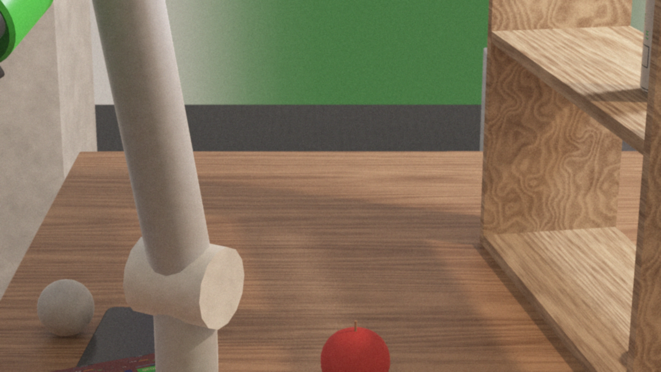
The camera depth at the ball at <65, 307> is 1.39 m.
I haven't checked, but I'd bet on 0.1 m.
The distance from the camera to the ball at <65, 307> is 1.39 m.
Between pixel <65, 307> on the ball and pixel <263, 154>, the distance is 0.66 m.
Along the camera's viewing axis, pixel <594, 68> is 1.41 m out.
